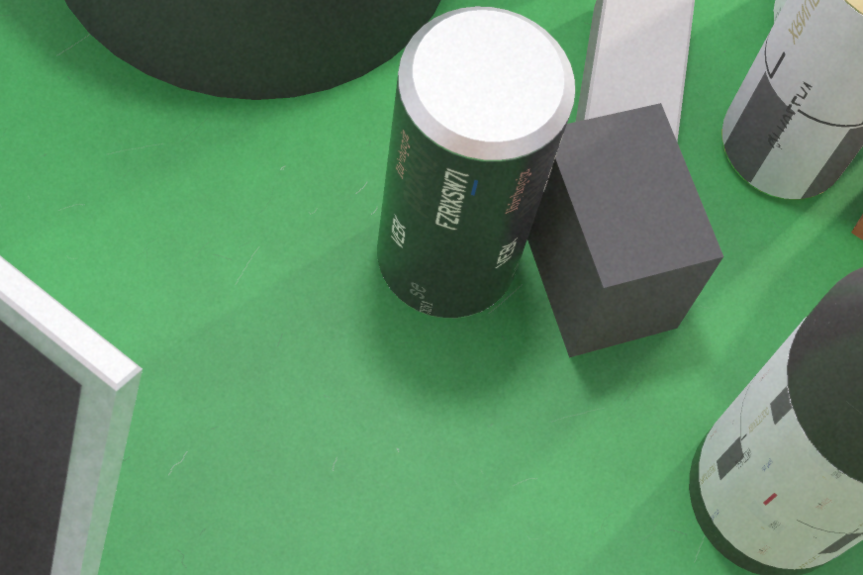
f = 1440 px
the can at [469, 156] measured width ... 5.1 centimetres.
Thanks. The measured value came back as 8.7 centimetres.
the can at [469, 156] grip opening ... 8.7 centimetres.
